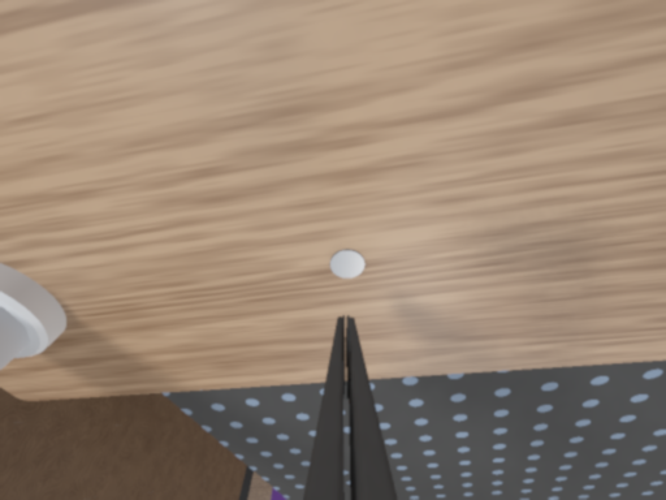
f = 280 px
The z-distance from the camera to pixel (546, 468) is 36 centimetres.
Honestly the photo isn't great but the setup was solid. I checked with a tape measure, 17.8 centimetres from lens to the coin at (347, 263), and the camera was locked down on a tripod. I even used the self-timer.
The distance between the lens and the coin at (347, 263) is 17.8 centimetres.
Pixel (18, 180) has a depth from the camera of 15.5 centimetres.
